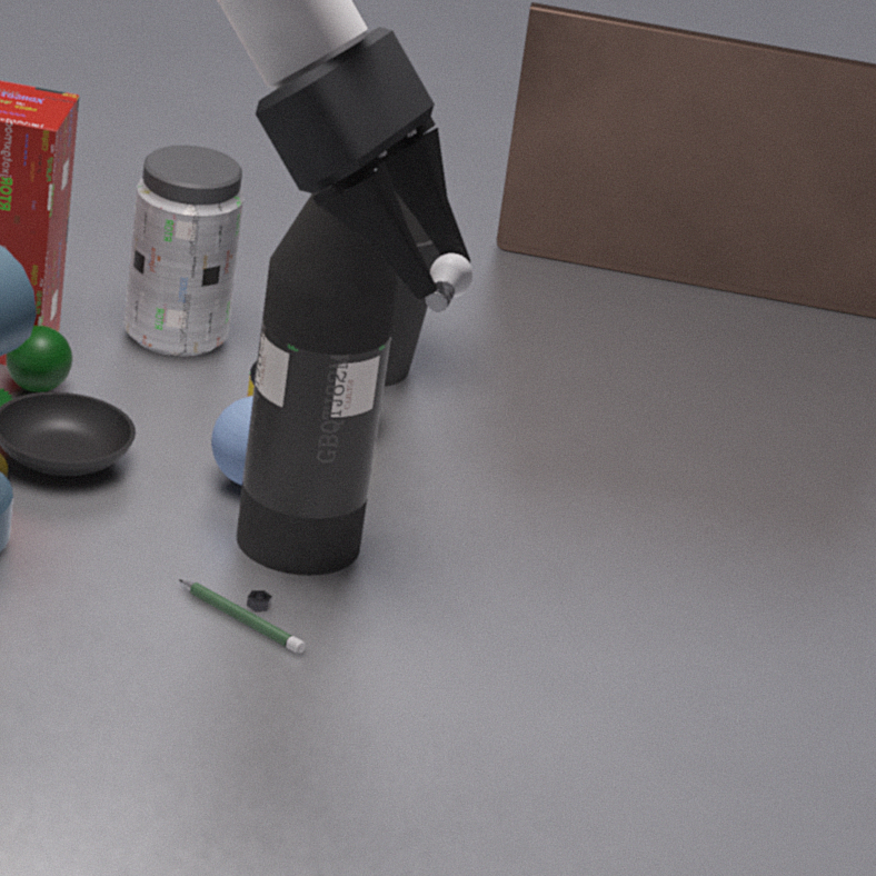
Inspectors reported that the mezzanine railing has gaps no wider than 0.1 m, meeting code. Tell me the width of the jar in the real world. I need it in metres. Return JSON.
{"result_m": 0.07}

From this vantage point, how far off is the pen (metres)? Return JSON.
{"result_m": 1.79}

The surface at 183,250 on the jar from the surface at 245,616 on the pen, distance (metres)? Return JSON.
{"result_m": 0.33}

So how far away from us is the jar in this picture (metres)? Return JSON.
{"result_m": 2.02}

